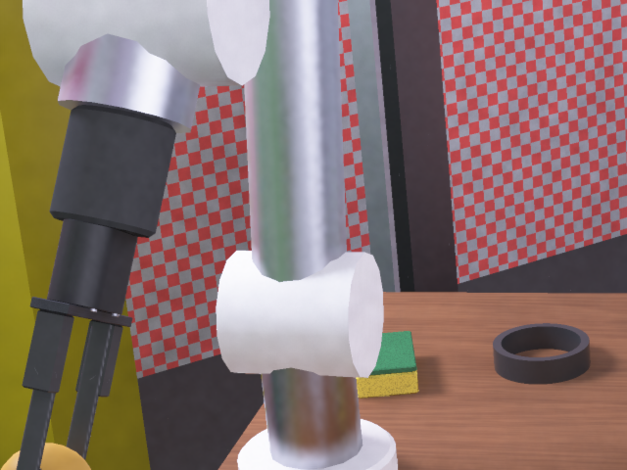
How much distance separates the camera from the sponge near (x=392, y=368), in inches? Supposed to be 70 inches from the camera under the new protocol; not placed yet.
61.1 inches
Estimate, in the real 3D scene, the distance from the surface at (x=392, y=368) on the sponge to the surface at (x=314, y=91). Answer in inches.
14.1 inches
